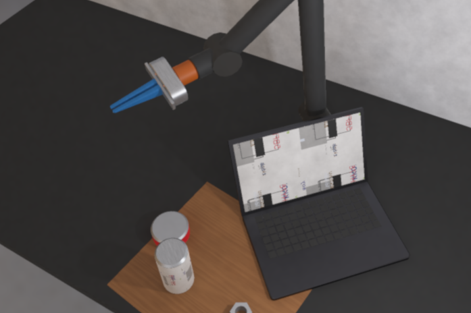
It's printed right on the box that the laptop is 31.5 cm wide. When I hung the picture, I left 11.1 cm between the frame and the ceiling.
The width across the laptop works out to 31.5 cm.
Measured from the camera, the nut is 104.8 cm away.
